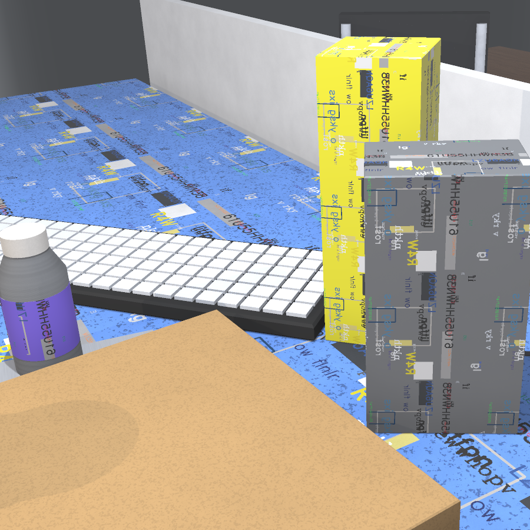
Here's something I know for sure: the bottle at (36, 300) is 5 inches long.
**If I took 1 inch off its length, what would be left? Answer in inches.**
4 inches

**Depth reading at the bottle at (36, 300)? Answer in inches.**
approximately 27 inches

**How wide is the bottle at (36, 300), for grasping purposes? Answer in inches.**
approximately 2 inches

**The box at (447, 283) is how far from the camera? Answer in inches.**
approximately 22 inches

